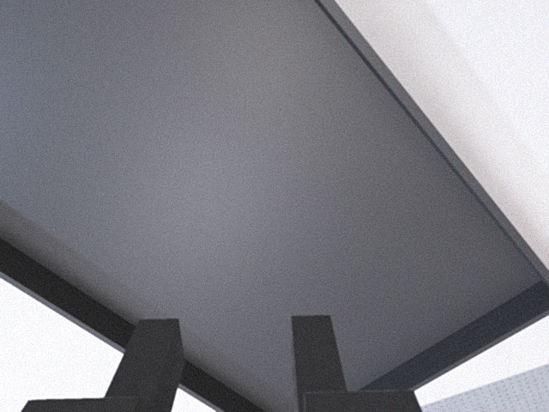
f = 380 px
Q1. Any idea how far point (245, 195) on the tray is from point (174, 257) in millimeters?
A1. 51

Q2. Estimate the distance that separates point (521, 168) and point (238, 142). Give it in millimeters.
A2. 130

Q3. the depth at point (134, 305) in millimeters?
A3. 207

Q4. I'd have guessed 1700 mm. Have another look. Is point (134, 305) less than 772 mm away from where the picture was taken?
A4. yes

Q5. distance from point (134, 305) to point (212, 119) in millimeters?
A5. 113

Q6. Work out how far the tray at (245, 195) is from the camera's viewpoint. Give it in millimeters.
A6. 177

